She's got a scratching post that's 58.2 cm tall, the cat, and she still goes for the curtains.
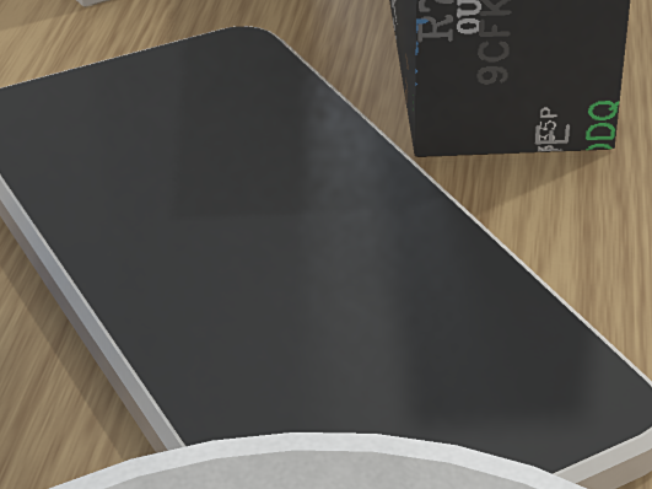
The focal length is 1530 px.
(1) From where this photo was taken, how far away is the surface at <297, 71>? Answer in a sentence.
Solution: It's 30.2 cm away.
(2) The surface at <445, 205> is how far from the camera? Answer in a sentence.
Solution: It's about 26.4 cm away.
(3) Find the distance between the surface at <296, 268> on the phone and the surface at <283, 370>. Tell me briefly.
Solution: 2.5 cm
